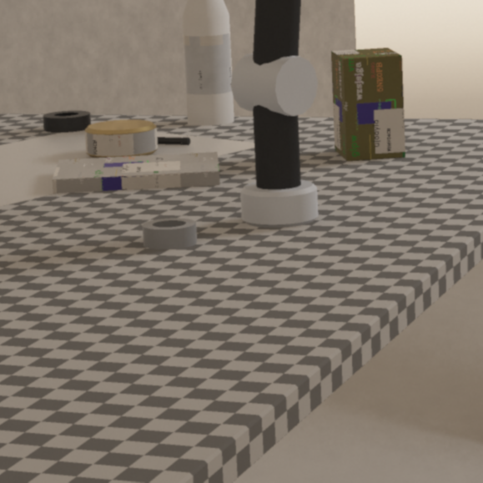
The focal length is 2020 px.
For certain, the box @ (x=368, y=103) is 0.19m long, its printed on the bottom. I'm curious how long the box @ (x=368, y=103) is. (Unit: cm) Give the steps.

Physical size = 19.0 cm, as given
There's nothing to calculate: the length is 19.0 cm.
